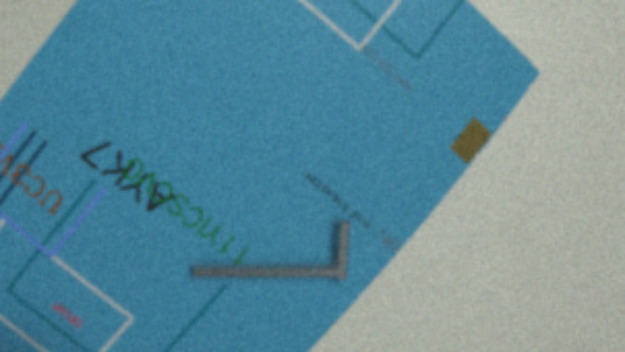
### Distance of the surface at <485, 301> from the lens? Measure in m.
Roughly 0.247m

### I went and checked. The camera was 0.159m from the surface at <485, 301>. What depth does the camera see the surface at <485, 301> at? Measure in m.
0.159m

